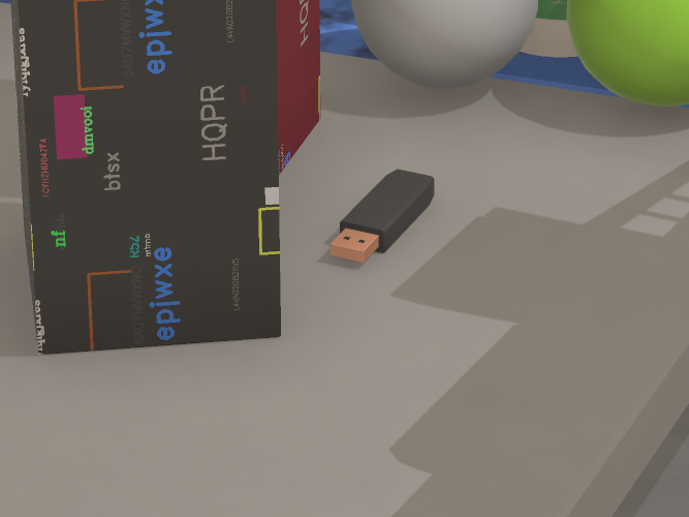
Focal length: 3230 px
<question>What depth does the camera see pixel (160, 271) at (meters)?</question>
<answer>~0.989 meters</answer>
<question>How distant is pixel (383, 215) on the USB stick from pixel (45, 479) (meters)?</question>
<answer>~0.175 meters</answer>
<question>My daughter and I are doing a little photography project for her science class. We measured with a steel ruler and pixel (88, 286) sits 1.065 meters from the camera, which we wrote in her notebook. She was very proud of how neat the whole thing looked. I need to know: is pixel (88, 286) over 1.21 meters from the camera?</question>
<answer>no</answer>
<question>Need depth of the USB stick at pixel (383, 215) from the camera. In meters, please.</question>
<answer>~1.14 meters</answer>
